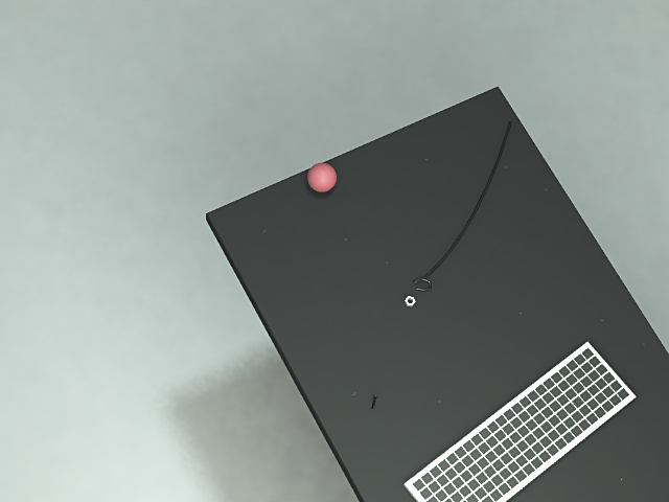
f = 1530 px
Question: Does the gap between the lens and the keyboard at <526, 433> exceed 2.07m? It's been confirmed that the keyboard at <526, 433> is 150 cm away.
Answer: no

